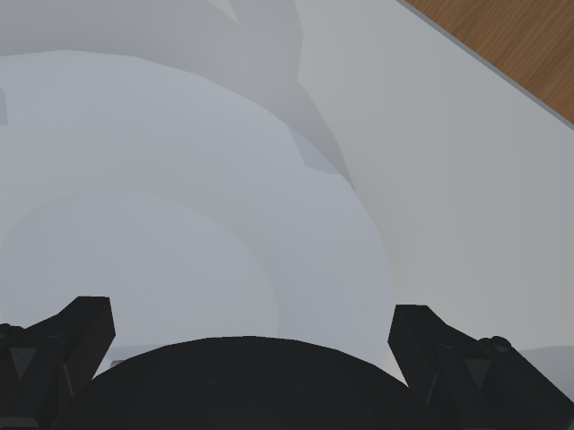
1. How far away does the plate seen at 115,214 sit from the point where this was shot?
around 14.1 centimeters
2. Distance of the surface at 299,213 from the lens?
around 13.5 centimeters
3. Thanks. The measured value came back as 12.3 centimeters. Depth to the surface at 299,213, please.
12.3 centimeters
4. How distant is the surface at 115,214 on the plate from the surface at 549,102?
around 92.8 centimeters
